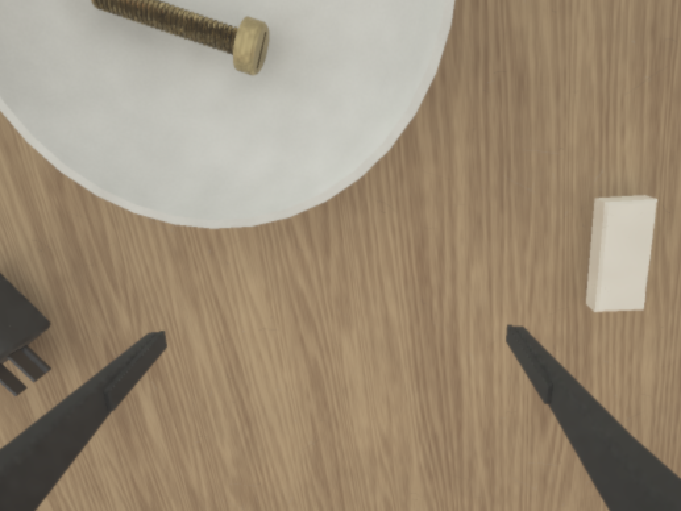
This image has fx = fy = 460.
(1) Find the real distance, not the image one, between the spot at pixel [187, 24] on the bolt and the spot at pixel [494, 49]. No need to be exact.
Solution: 11cm
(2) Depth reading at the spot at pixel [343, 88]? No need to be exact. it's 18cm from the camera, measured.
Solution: 18cm
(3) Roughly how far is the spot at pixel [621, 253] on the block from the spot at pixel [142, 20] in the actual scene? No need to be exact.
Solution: 21cm
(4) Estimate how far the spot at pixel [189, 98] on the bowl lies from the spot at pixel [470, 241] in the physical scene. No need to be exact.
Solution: 14cm
